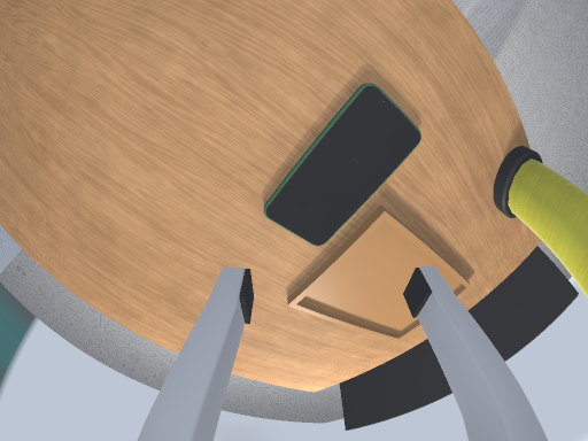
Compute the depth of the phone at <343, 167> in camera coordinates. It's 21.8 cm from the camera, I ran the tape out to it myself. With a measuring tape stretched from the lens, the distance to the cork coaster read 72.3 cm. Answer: 21.8 cm.
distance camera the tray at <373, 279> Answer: 31.3 cm.
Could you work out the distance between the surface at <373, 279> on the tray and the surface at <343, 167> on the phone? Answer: 17.9 cm.
